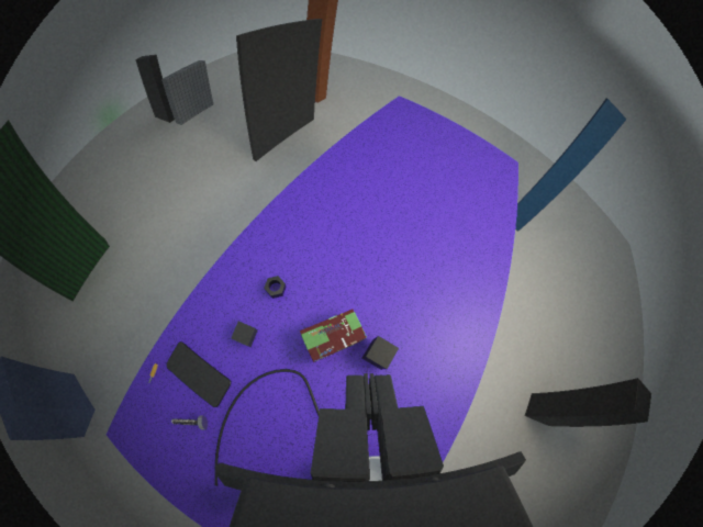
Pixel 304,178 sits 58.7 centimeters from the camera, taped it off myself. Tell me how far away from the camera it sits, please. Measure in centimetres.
58.7 cm

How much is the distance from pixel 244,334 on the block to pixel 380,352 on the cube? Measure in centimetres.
~23.6 cm

